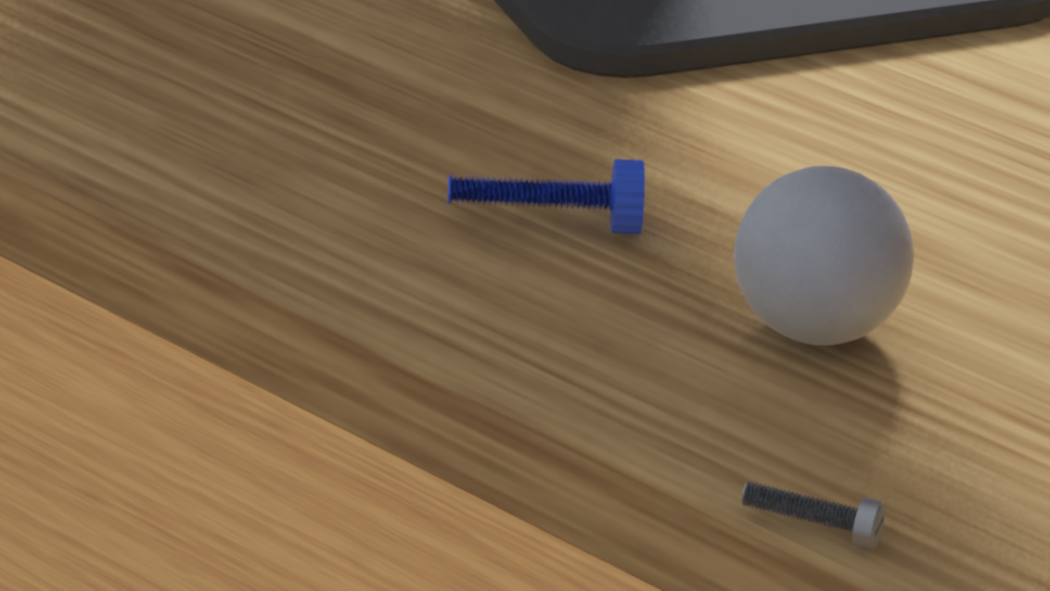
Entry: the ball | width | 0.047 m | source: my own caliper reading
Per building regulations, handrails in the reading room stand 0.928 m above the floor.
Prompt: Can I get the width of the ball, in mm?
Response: 47 millimeters

